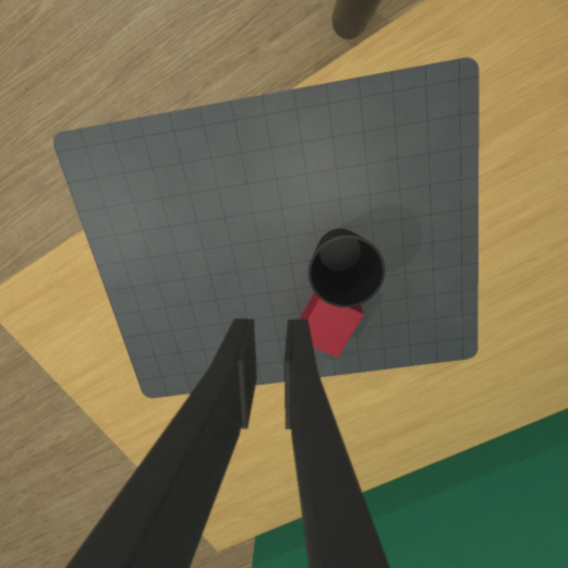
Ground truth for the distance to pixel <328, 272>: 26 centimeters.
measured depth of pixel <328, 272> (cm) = 26
